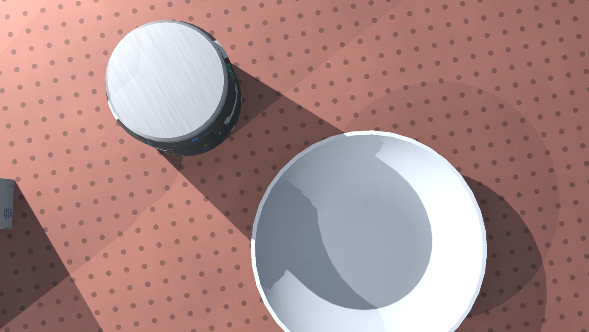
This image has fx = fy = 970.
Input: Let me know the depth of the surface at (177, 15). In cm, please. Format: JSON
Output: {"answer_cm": 75.2}
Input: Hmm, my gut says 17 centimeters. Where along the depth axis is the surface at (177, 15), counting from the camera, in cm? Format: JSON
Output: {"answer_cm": 75.2}
